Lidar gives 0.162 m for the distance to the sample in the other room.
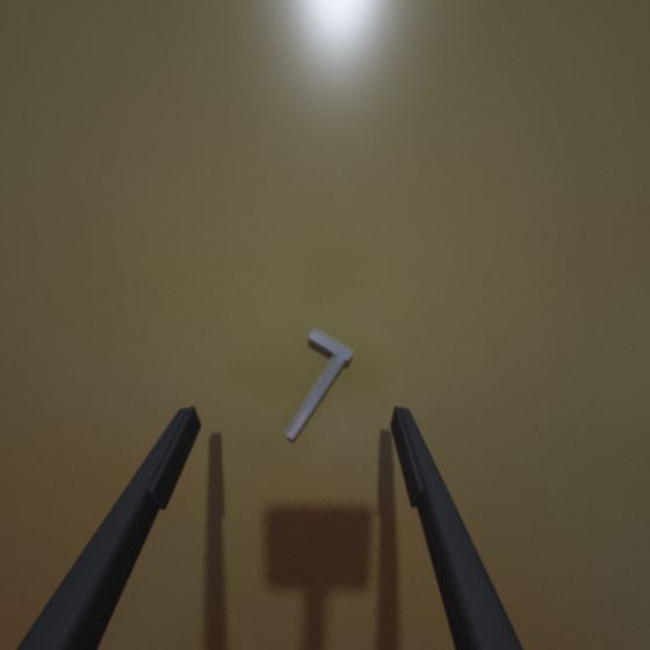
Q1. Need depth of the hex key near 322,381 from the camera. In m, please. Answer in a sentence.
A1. The hex key near 322,381 is at a depth of 0.139 m.

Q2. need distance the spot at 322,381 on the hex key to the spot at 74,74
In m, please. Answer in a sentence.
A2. Measured in 3D, the distance from the spot at 322,381 on the hex key to the spot at 74,74 is 0.18 m.

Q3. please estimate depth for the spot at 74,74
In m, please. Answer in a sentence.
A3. The spot at 74,74 has a depth from the camera of 0.119 m.

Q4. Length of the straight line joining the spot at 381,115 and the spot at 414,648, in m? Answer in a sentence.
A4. The distance from the spot at 381,115 to the spot at 414,648 is 0.325 m.

